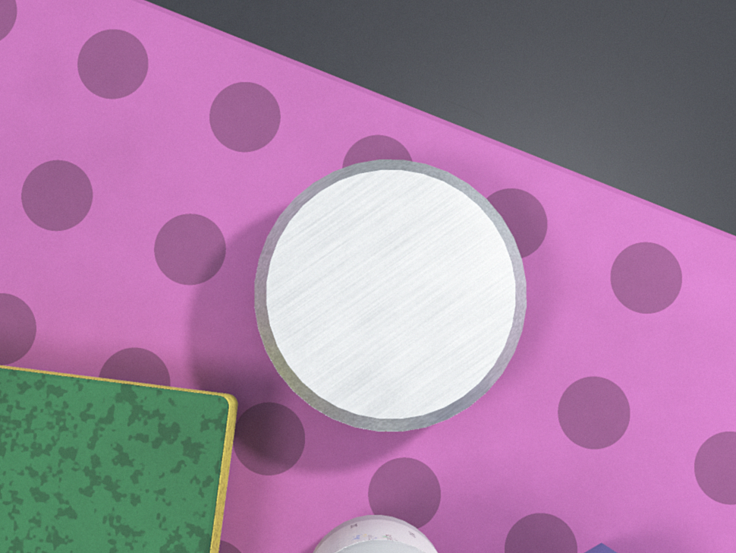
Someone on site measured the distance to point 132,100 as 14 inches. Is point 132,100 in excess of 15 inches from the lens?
No

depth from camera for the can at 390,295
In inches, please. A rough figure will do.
~13 inches

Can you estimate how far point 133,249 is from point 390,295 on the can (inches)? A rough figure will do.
~3 inches

